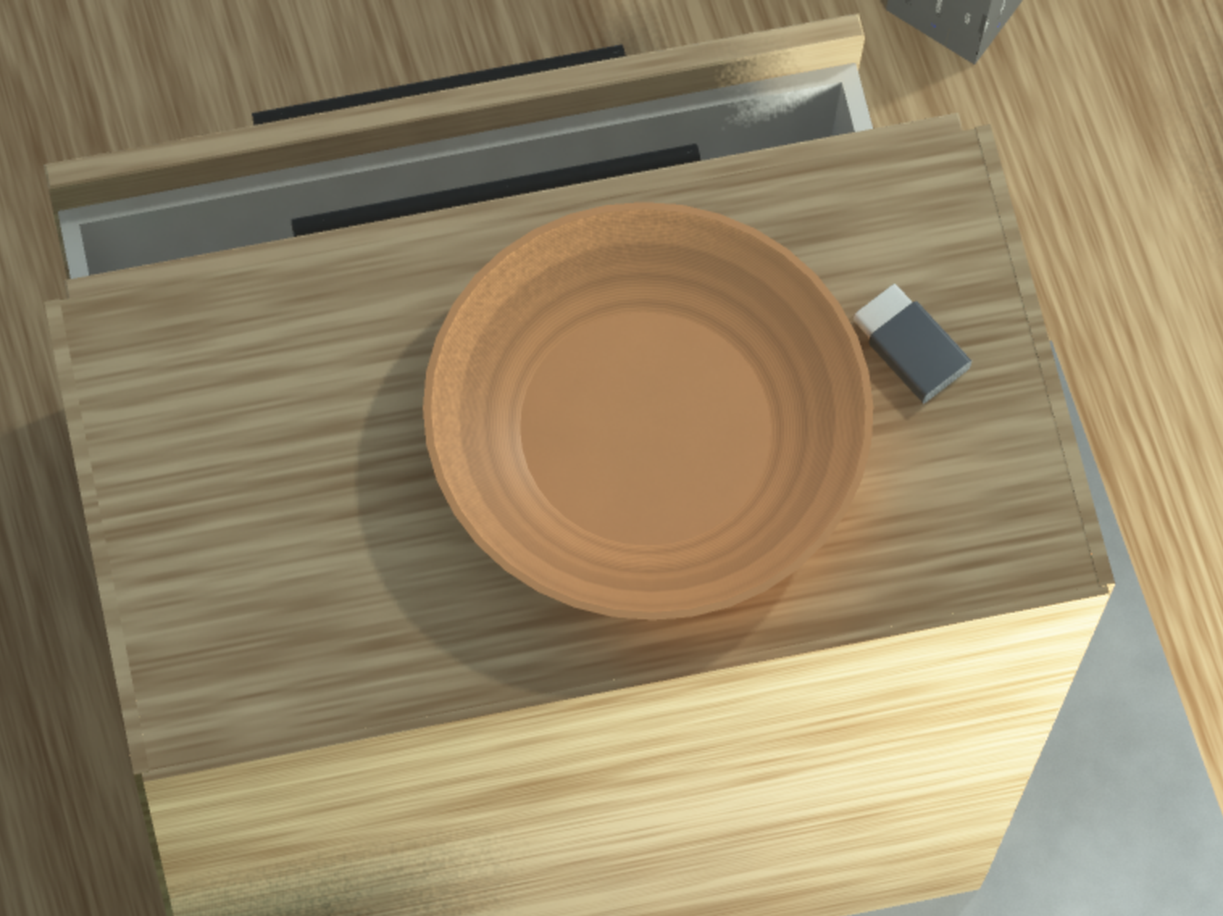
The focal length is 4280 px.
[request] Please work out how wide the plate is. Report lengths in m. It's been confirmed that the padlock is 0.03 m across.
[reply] 0.17
